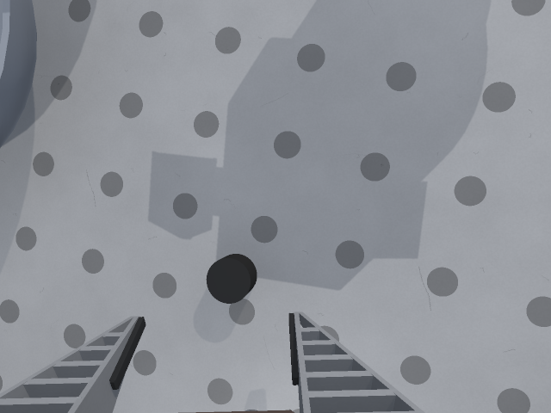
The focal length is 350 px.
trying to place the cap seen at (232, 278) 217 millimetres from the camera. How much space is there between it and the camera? 146 millimetres
